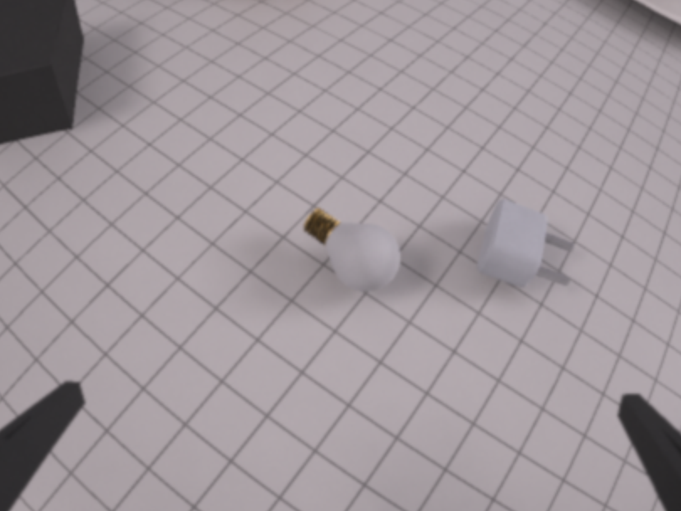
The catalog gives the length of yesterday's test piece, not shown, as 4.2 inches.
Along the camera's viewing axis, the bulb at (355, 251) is 8 inches out.
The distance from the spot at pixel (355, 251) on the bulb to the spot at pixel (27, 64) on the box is 6.9 inches.
